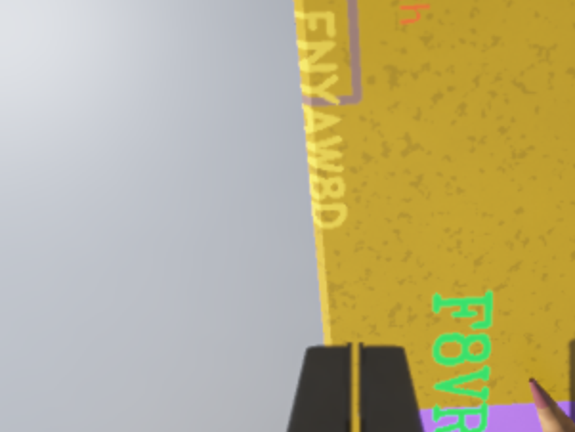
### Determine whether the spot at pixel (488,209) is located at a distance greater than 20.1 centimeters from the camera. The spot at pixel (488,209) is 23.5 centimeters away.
yes

